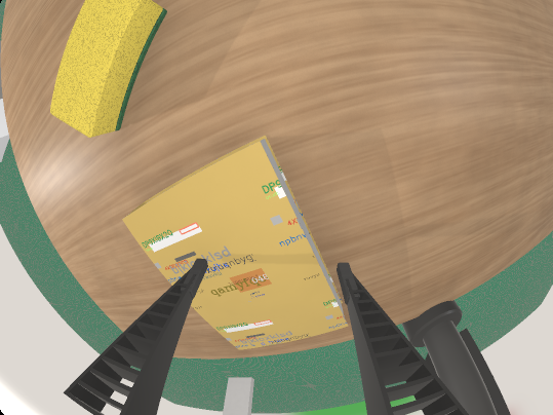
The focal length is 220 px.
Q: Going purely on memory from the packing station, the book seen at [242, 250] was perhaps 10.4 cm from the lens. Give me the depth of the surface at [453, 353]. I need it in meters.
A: 0.159
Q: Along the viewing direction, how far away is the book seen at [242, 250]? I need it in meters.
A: 0.146
